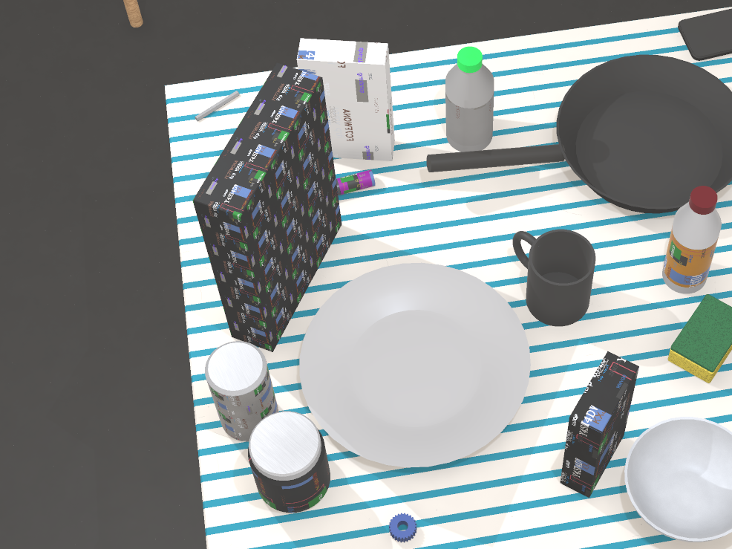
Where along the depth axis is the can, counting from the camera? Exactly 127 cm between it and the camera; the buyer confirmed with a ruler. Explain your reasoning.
Depth = 127.0 cm, as given
There's nothing to calculate: the depth is 127.0 cm.
